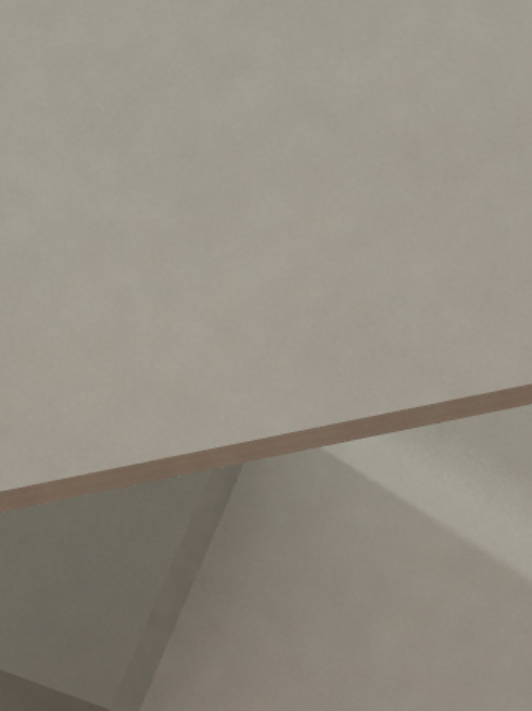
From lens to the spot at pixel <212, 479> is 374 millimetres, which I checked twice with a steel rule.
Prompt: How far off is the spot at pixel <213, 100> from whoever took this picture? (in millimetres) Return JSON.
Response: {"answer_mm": 292}

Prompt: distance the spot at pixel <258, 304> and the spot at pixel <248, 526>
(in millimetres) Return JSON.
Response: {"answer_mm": 118}

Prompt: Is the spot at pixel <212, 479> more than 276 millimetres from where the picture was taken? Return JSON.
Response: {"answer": true}

